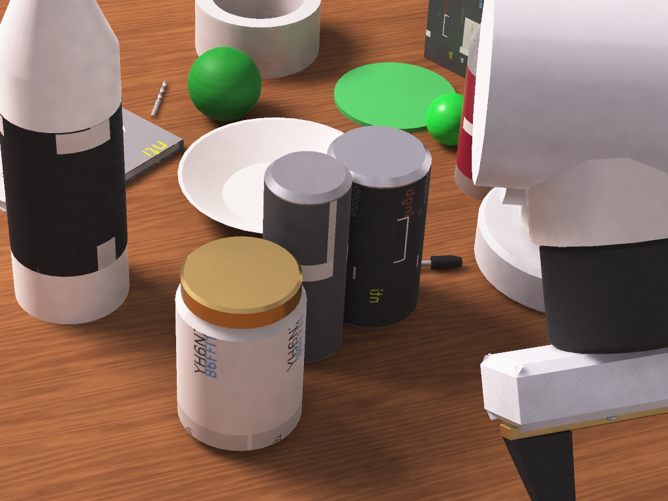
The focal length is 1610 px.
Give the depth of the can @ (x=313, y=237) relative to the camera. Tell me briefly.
About 961 millimeters.
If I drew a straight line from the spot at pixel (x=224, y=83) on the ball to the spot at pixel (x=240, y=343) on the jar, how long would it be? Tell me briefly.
That's roughly 351 millimeters.
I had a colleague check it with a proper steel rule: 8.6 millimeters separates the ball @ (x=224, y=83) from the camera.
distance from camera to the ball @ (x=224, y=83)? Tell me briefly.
Roughly 1206 millimeters. The 8.6 millimeters figure must have the wrong number or unit.
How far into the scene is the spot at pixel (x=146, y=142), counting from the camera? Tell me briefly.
The spot at pixel (x=146, y=142) sits about 1201 millimeters away.
